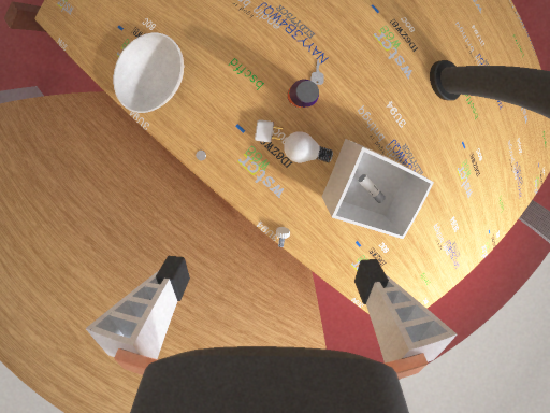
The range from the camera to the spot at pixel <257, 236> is 116.8 cm.
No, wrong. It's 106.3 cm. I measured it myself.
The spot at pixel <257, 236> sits 106.3 cm from the camera.
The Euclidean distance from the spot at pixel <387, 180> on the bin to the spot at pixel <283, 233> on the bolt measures 22.6 cm.
